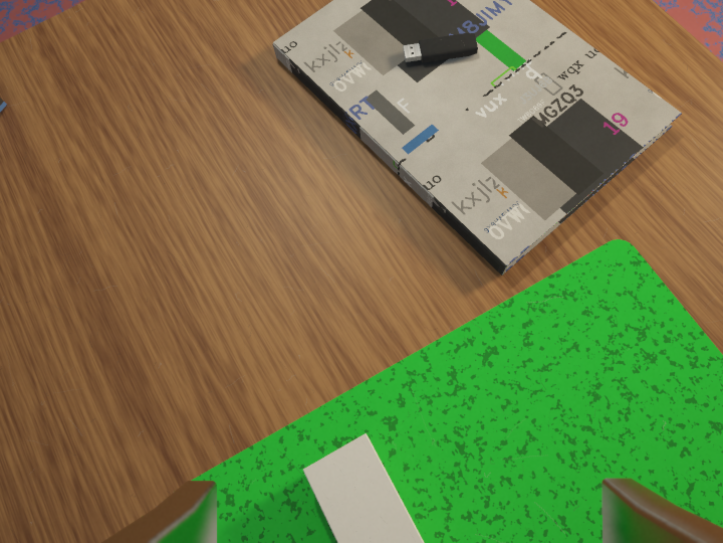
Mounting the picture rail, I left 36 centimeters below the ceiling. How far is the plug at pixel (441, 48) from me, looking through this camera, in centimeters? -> The camera is 41.2 centimeters from the plug at pixel (441, 48).
